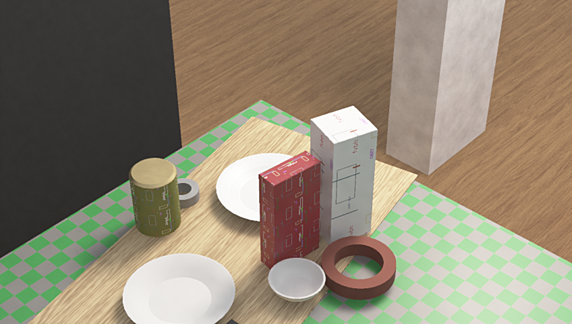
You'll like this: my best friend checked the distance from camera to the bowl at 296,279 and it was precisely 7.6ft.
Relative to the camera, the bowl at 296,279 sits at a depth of 7.6ft.
